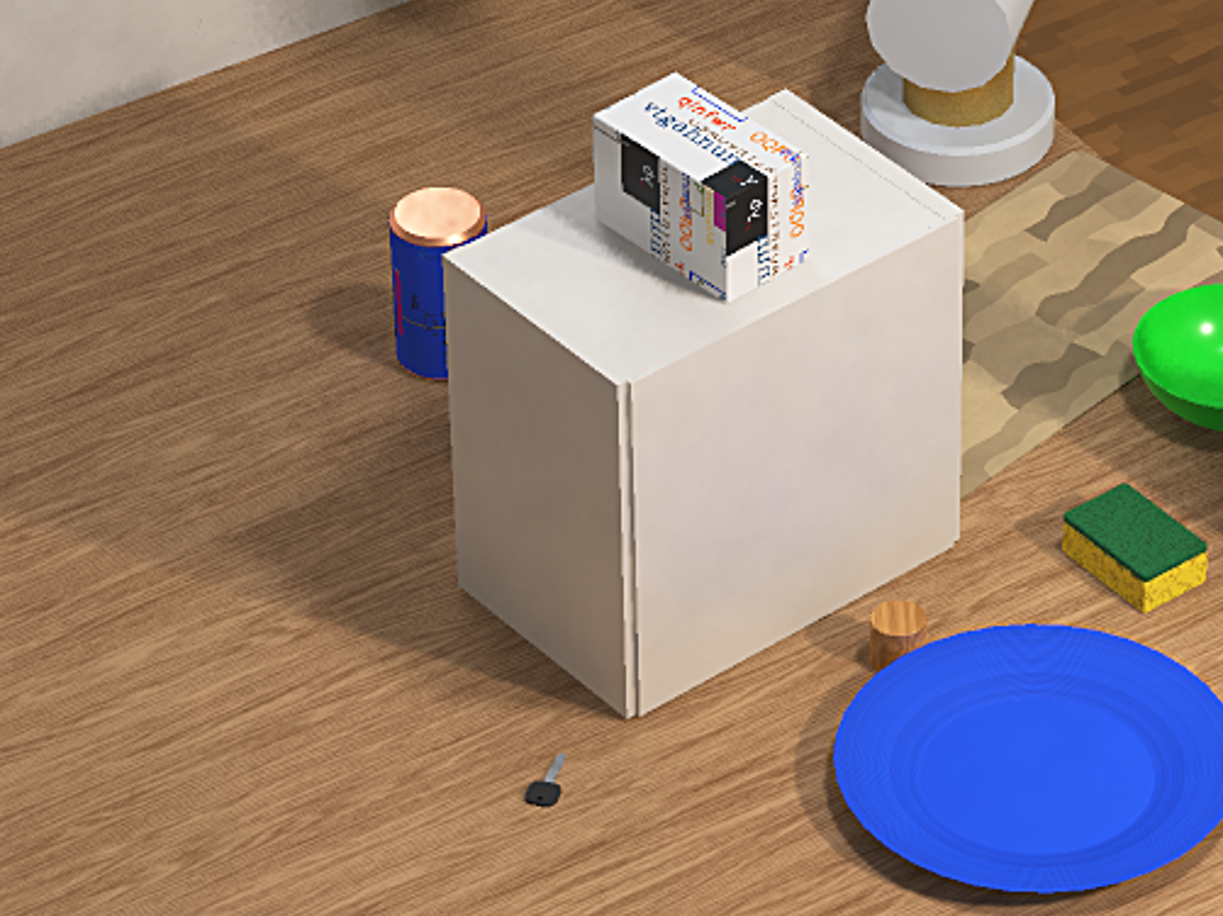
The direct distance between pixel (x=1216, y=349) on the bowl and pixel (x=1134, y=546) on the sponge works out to 0.25 meters.
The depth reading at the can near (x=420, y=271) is 4.37 meters.
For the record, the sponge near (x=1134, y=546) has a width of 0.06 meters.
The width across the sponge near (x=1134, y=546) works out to 0.06 meters.
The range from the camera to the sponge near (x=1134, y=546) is 4.14 meters.
